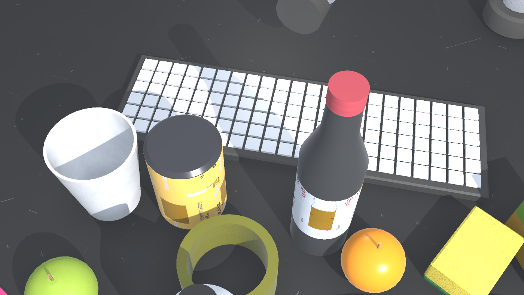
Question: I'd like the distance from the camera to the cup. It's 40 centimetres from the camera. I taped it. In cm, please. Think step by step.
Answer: Distance from the camera ≈ 40.0 cm (given)
No estimate is needed, so the answer is 40.0 cm.
